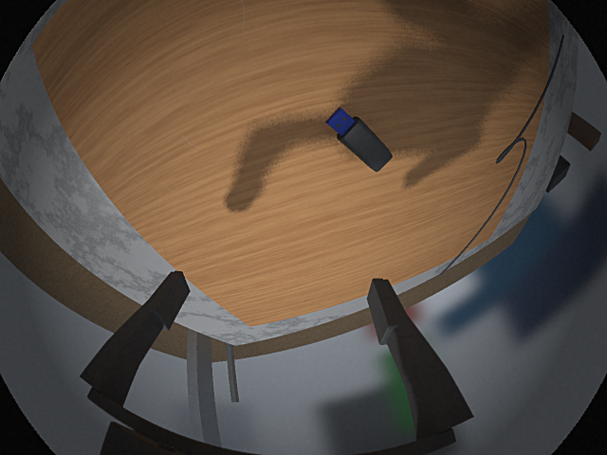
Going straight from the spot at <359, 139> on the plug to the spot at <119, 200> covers 16.9 cm.
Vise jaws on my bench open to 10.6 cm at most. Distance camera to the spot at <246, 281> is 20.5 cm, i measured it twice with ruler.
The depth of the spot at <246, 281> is 20.5 cm.
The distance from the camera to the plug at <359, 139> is 11.2 cm.
